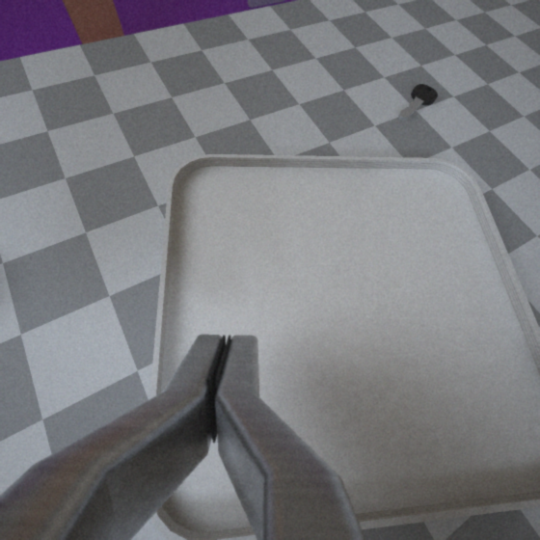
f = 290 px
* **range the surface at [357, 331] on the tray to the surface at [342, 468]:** 57 mm
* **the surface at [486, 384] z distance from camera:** 137 mm
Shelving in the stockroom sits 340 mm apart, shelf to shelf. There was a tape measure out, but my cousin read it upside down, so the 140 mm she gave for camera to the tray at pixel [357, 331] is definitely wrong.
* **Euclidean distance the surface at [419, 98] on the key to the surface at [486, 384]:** 196 mm
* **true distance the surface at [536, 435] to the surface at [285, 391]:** 115 mm
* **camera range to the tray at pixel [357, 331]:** 141 mm
